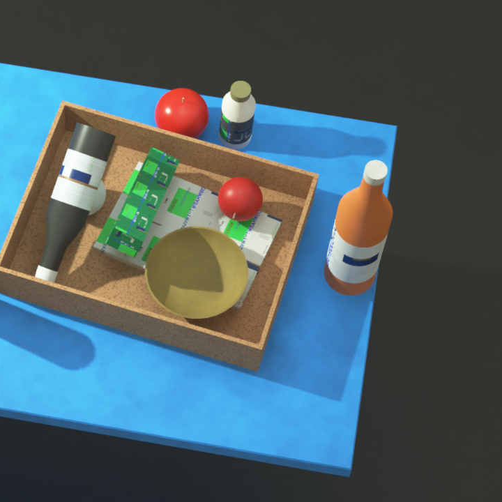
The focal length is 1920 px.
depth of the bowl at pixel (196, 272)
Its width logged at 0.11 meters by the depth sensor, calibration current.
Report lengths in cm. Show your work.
Real size = 11.0 cm (as stated)
Edges: (145, 272), (247, 272)
Apparent size = 247 - 145 = 102 px
Depth = focal length · real size / apparent size = 1920 · 11.0 / 102 = 207.1 cm
